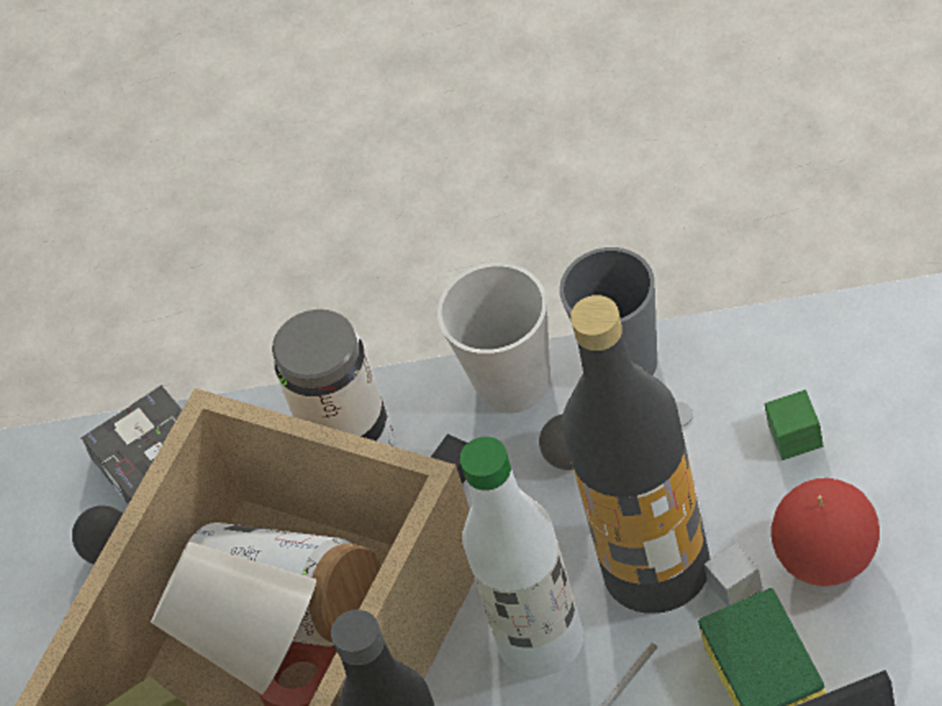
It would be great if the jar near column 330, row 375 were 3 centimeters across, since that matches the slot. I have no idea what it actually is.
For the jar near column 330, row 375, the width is 6 centimeters.
